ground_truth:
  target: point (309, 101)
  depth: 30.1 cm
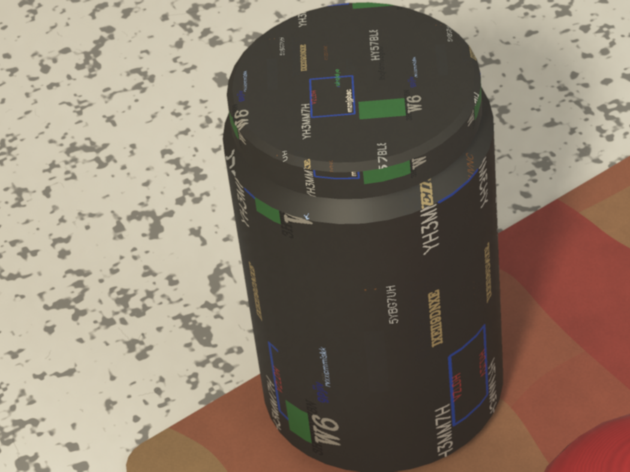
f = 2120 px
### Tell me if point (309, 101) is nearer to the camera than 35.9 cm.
Yes

